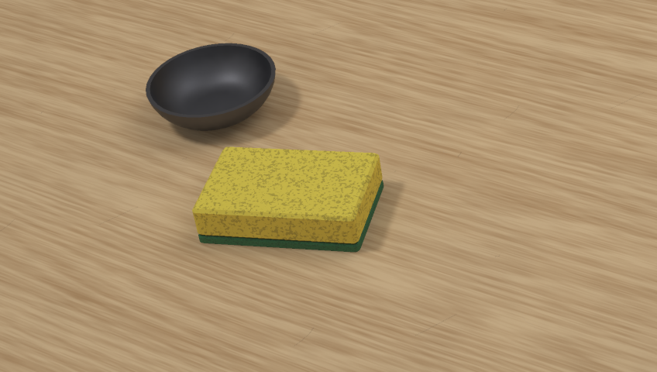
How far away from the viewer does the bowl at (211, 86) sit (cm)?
116.9 cm

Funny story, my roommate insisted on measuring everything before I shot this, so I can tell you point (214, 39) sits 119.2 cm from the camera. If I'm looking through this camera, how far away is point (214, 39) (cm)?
119.2 cm

